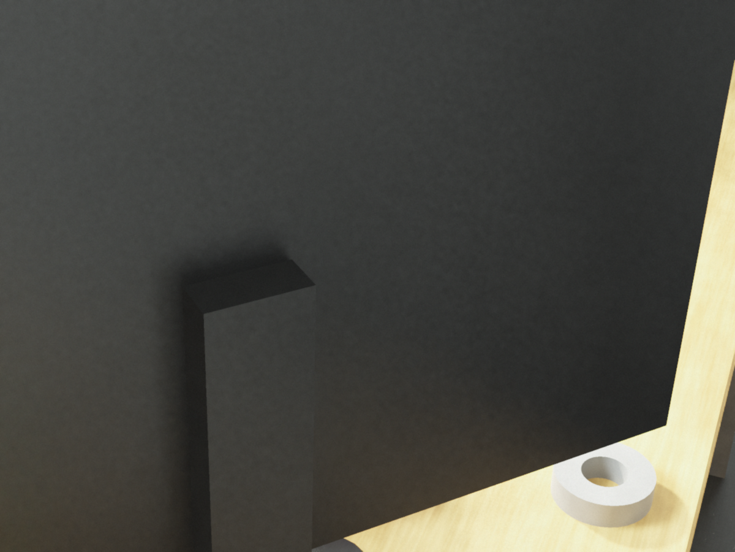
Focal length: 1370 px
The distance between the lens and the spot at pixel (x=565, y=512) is 0.91 m.
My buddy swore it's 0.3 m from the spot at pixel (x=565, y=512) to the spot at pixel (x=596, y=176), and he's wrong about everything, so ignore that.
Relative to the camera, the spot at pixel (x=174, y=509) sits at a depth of 0.68 m.
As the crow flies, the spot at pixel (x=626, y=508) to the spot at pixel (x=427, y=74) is 0.39 m.
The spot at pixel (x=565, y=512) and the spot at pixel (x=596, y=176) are 0.29 m apart.
